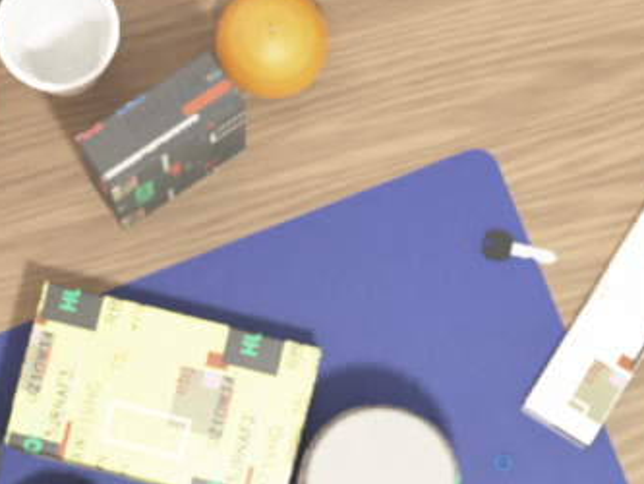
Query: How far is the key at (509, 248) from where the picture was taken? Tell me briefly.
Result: 1.99 m from the camera.
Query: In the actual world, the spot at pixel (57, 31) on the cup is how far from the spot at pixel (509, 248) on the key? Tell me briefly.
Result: approx 0.3 m
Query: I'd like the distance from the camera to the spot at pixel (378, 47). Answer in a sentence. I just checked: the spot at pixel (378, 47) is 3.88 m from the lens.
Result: The stated value is 3.88 m.
